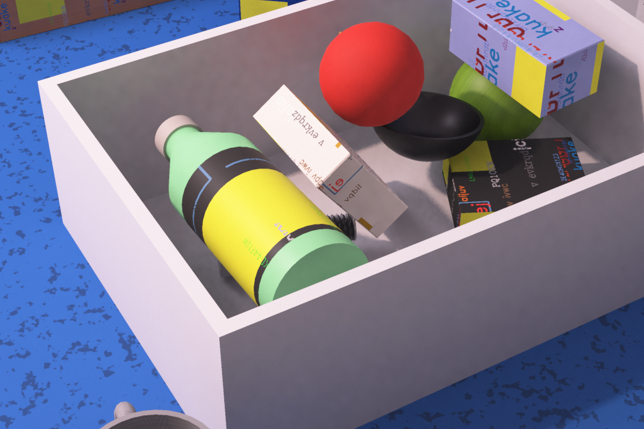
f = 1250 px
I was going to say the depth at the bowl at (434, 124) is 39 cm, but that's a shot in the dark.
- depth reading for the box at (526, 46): 83.1 cm
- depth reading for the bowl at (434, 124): 90.3 cm
